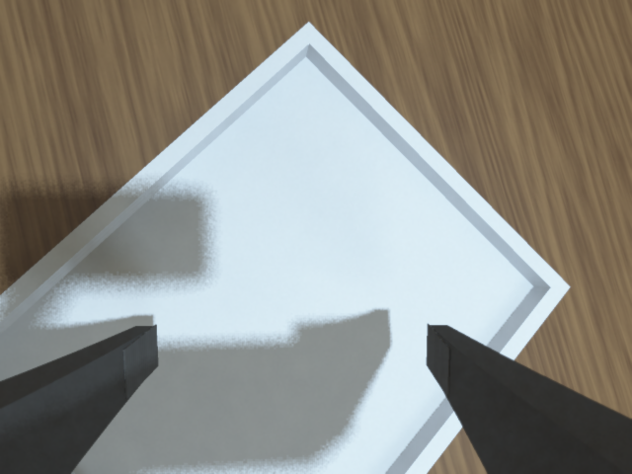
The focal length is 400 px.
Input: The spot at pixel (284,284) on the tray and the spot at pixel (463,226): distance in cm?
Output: 9.7 centimeters
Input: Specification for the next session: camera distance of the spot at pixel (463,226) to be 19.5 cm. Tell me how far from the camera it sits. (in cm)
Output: 20.5 centimeters
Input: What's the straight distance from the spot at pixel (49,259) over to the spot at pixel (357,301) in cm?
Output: 13.4 centimeters
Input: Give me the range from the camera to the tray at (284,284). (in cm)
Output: 18.7 centimeters
